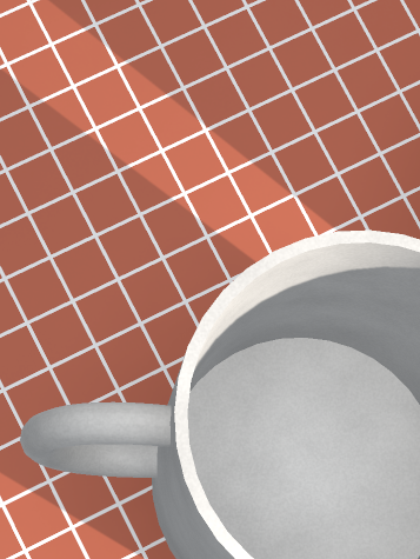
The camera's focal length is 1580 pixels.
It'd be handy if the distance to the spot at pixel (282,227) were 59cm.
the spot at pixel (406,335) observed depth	44cm
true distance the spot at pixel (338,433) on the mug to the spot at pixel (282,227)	7cm
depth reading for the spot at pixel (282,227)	49cm
